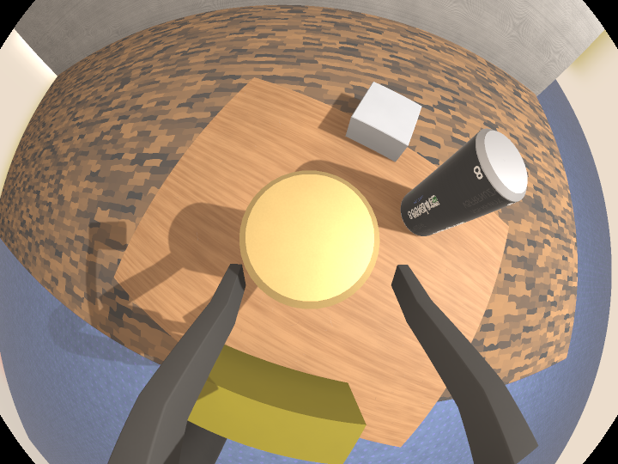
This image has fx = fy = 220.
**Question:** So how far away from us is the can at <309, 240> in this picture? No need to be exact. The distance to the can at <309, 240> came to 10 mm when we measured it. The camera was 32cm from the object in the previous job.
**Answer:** About 10cm, going by the photo. Is 10 mm a typo?

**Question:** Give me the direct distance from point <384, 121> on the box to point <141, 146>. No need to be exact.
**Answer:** It's about 32cm.

